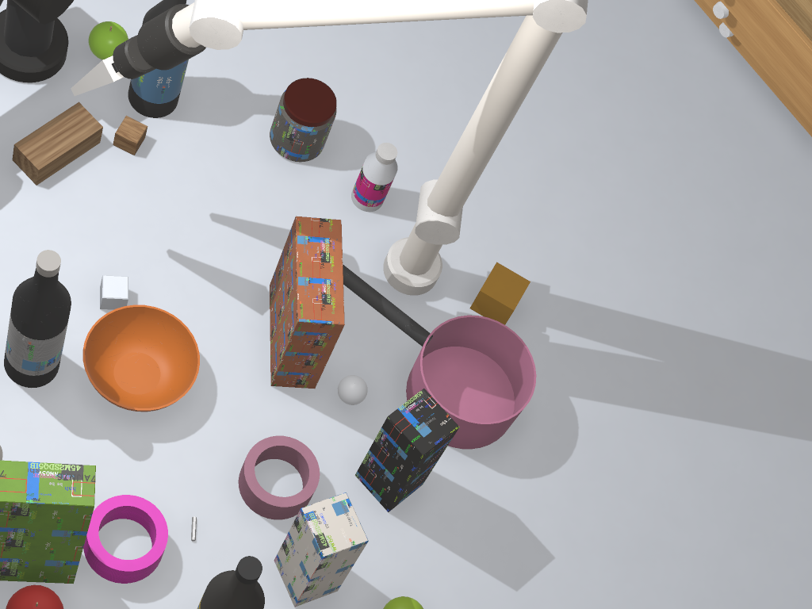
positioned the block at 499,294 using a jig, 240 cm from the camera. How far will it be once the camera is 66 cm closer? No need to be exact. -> Going by the figure you gave, it's 174 cm.
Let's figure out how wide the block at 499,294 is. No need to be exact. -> 5 cm
